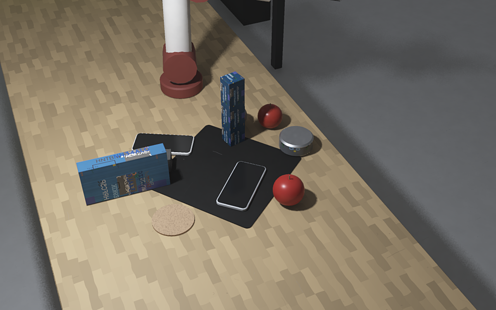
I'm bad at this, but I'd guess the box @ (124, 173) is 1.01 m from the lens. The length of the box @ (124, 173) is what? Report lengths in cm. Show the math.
Distance from the camera ≈ 131.8 cm
Edge pixels: (81, 183), (167, 163)
Apparent size = √((167 − 81)² + (183 − 163)²) = 88 px
Focal length ≈ 600 px
Physical size = distance from the camera × apparent size / focal length = 131.8 × 88 / 600 = 19.3 cm
